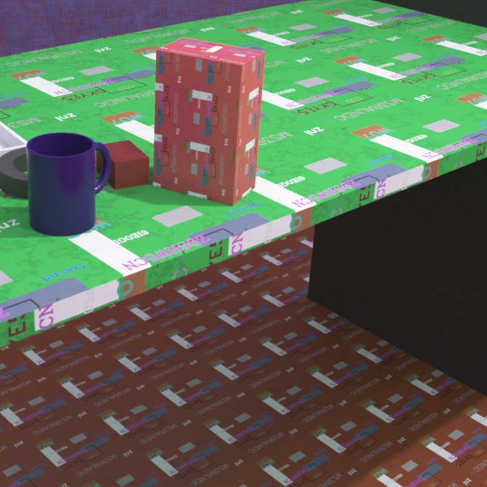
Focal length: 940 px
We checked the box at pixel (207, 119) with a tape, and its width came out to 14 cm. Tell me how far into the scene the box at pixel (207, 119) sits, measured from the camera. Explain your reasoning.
Physical span = 14.0 cm (as stated)
Endpoints: (154, 117), (259, 125)
Apparent span = √((259 - 154)² + (125 - 117)²) = 105 px
Depth = focal length · physical span / apparent span = 940 · 14.0 / 105 = 125.3 cm
